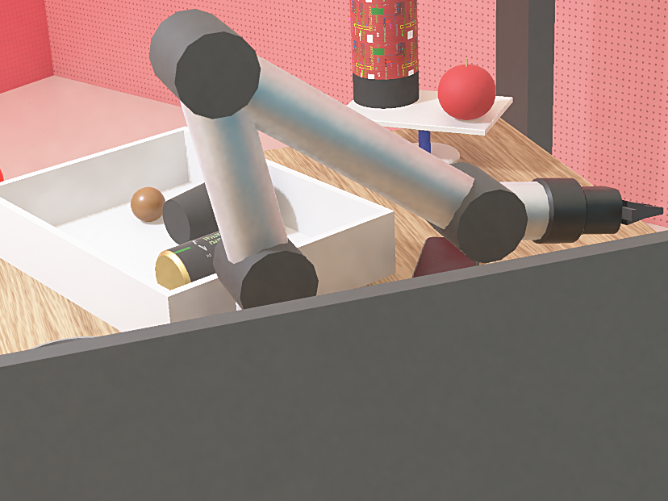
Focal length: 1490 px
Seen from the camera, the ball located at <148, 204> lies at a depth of 1.8 meters.
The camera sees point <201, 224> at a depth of 1.7 meters.
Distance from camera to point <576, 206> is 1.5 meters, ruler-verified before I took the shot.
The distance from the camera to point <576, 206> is 1.5 meters.
